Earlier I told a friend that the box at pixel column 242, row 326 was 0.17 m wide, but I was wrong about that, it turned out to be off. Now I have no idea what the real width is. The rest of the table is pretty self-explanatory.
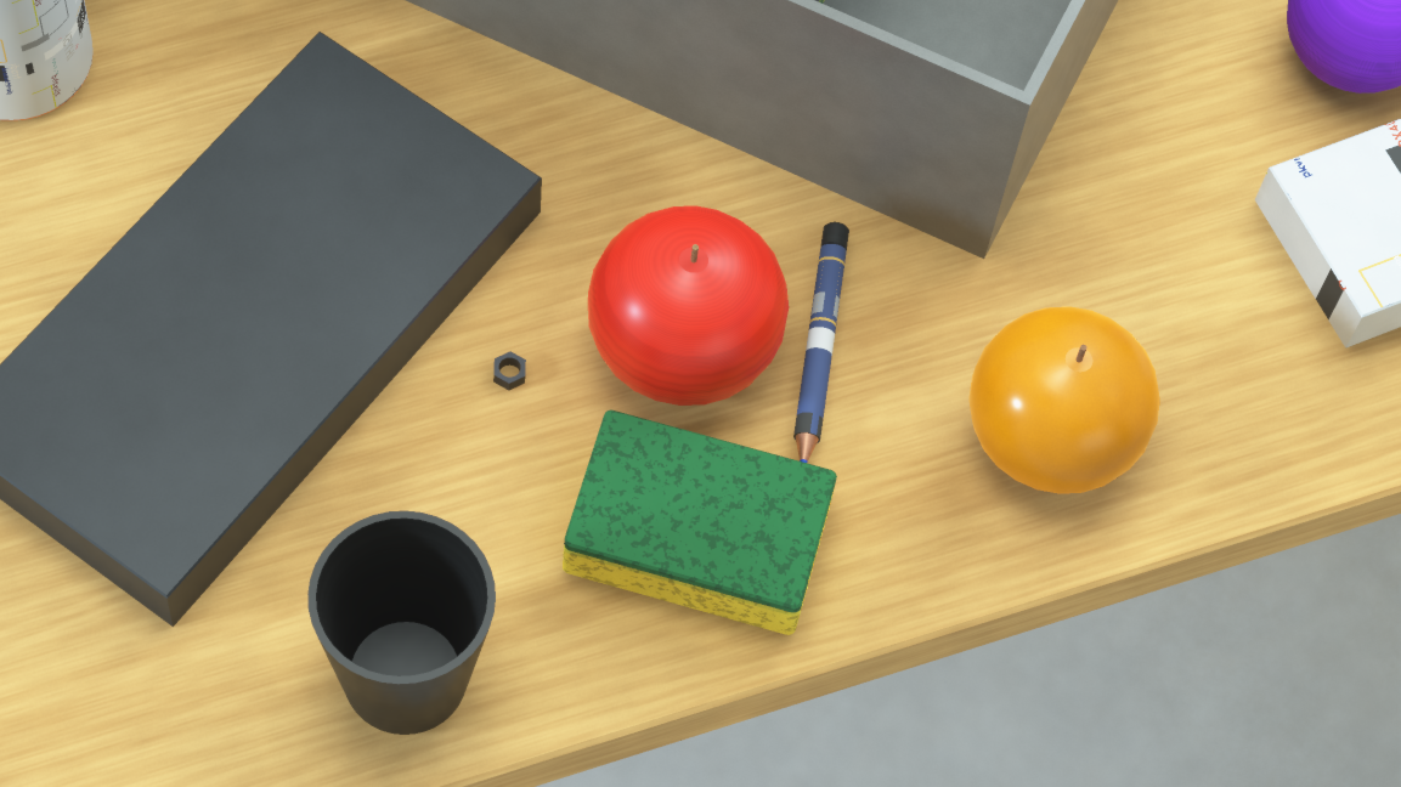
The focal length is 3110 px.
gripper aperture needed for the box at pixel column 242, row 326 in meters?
0.12 m
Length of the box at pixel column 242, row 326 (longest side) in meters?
0.24 m
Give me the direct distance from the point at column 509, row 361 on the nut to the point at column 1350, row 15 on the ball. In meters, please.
0.38 m
